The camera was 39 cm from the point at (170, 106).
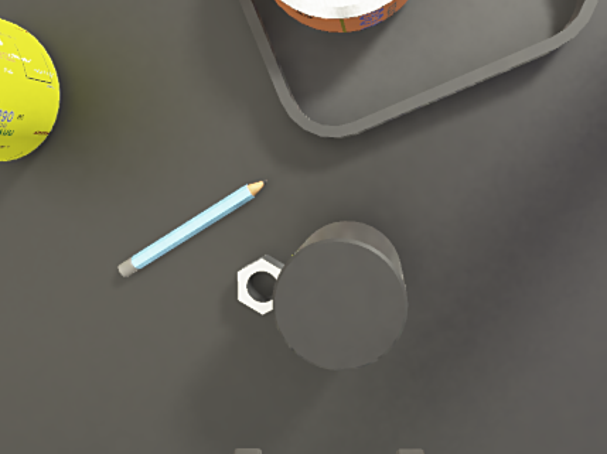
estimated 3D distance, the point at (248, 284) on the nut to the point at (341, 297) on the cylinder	10.5 cm
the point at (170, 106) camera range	39 cm
